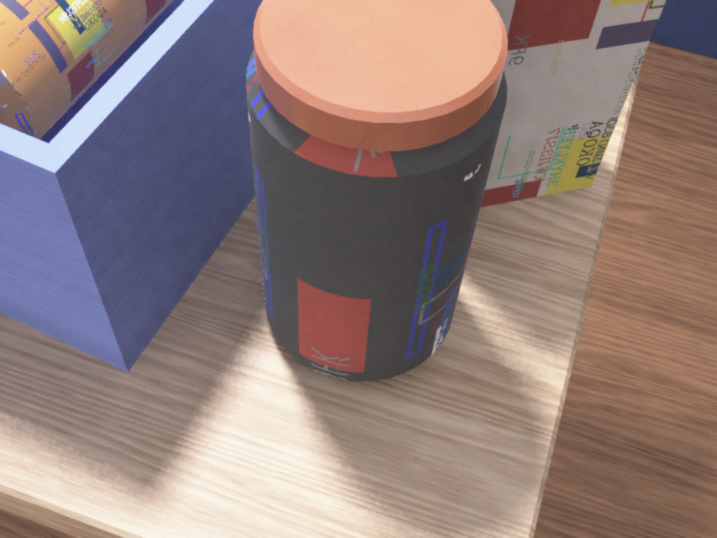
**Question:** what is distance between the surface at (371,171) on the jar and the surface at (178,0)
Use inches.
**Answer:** 11.1 inches

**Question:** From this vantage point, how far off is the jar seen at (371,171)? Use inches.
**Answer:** 9.5 inches

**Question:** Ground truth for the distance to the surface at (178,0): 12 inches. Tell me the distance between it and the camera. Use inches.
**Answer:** 12 inches

